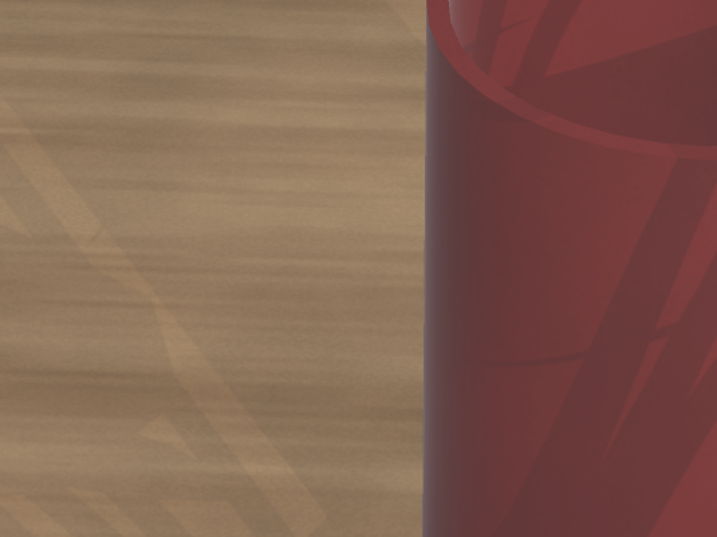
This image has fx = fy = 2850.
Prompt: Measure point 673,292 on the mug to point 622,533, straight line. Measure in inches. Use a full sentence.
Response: The vector from point 673,292 on the mug to point 622,533 has a length of 1.7in.

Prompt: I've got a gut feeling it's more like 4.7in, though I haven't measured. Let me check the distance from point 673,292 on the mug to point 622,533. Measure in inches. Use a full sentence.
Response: In the real scene, point 673,292 on the mug and point 622,533 are separated by 1.7in, point to point.

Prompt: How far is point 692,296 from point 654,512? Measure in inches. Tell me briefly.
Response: A string stretched from point 692,296 to point 654,512 would measure 1.5in.

